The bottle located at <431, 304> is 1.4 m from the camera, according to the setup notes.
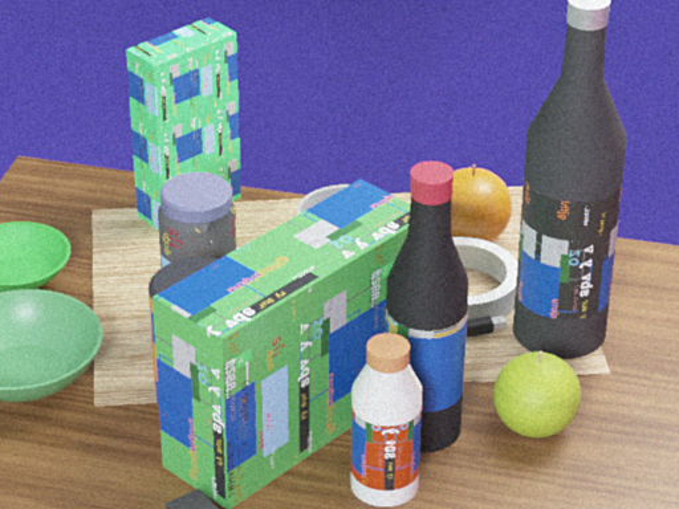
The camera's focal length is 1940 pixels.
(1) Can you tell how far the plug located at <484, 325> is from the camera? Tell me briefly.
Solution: Depth: 1.6 m.
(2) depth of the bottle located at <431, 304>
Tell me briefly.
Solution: 1.4 m, as you mentioned.
